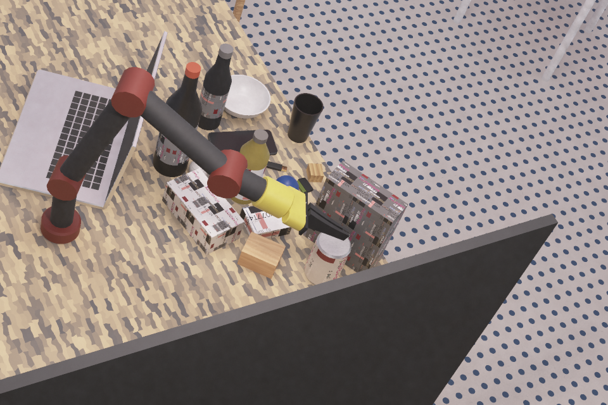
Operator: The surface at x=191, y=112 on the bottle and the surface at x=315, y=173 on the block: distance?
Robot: around 36 centimetres
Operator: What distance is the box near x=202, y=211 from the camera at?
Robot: around 234 centimetres
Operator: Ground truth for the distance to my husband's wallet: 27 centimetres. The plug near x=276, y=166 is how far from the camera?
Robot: around 254 centimetres
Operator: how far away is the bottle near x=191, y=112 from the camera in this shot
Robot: around 231 centimetres
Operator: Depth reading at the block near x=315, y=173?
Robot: around 254 centimetres
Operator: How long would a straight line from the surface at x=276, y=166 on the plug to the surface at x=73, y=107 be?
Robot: around 47 centimetres
